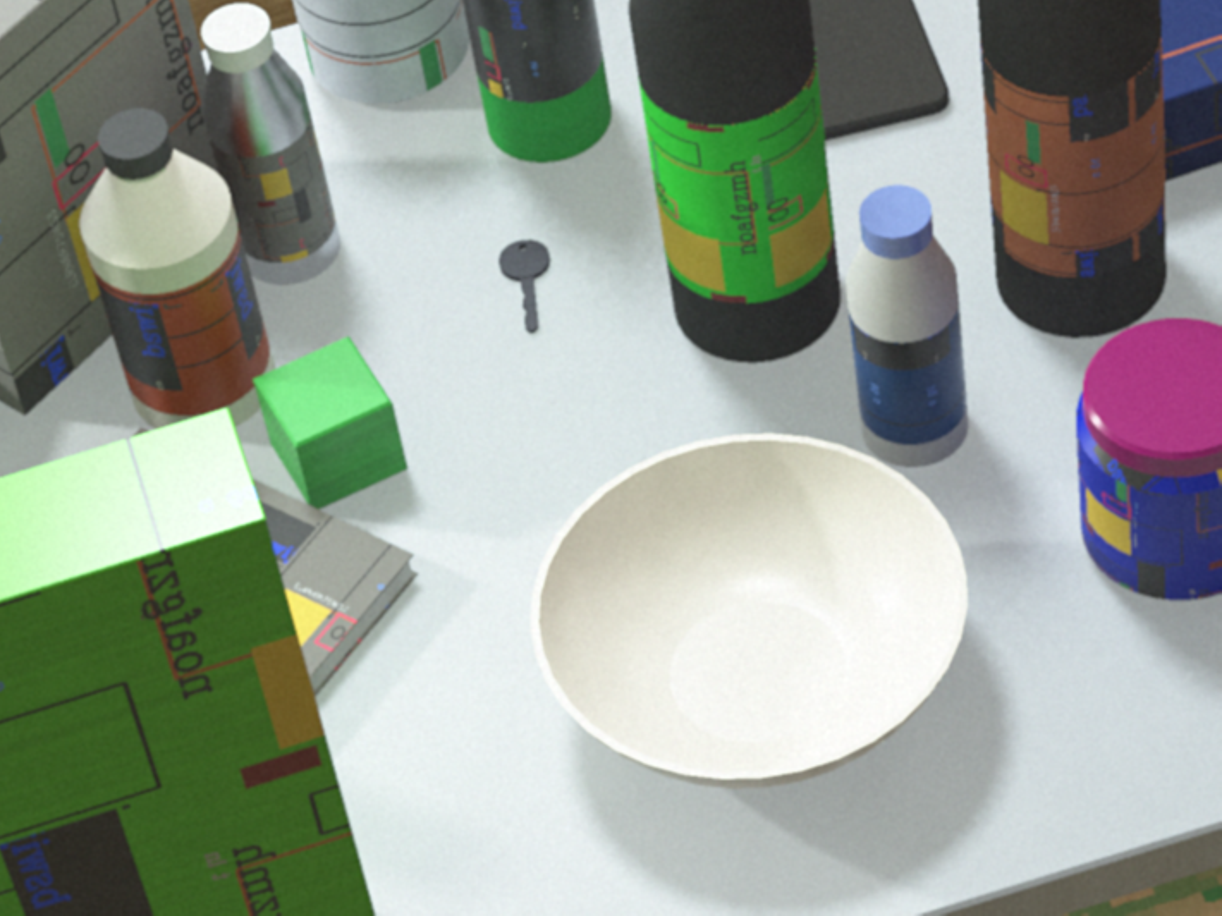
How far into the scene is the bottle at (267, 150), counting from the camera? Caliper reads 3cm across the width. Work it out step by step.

Actual span ≈ 3.0 cm (given)
Edges: (215, 156), (315, 131)
Span in pixels = sqrt((315 - 215)^2 + (156 - 131)^2) = 103 px
Focal length ≈ 4150 px
Distance from the camera = focal length * actual span / span in pixels = 4150 * 3.0 / 103 = 120.9 cm
